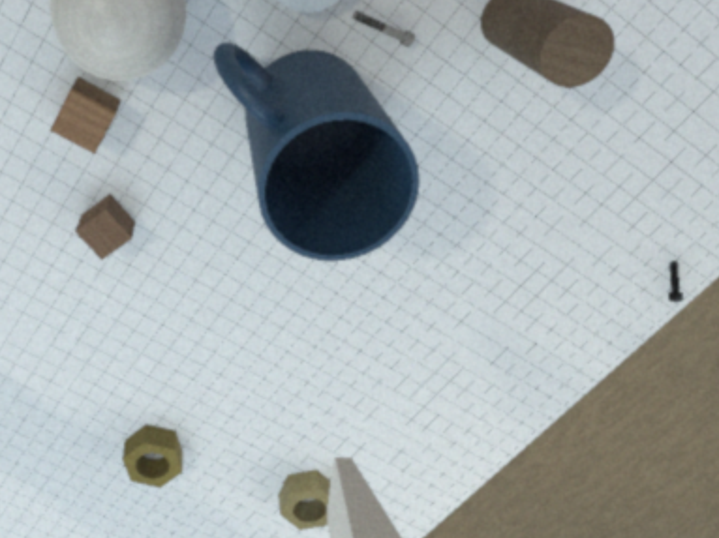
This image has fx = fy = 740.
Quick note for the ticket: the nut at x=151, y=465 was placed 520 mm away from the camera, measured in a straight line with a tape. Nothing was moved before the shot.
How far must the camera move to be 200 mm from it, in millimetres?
320
